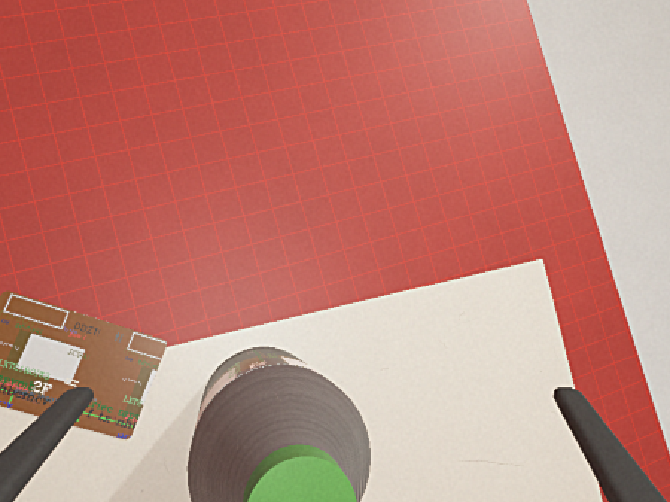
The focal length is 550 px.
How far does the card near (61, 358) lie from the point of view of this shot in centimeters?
29.8
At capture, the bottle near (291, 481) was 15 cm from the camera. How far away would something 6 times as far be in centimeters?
90
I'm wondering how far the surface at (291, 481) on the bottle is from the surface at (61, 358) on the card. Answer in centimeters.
19.6
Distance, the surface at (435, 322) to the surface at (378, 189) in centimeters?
8.9
